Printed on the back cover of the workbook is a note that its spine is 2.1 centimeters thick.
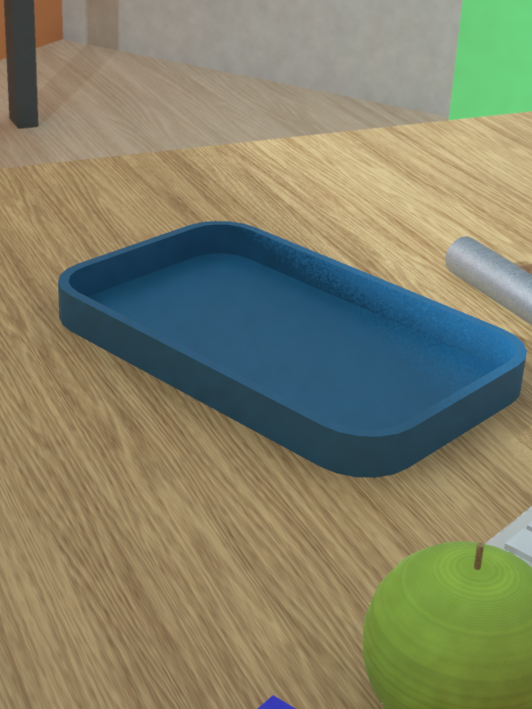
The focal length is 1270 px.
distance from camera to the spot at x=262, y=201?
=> 95.3 centimeters
